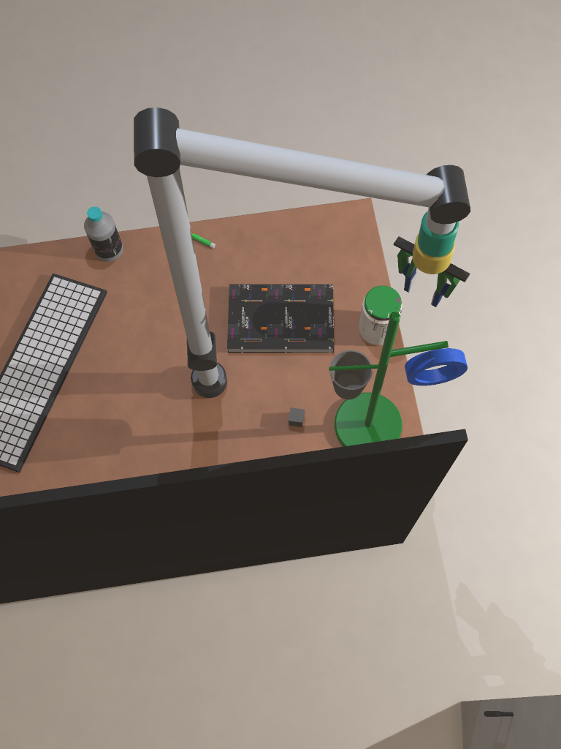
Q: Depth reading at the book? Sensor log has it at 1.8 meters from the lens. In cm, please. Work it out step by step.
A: Depth ≈ 180.0 cm, as given
Answer: 180.0 cm
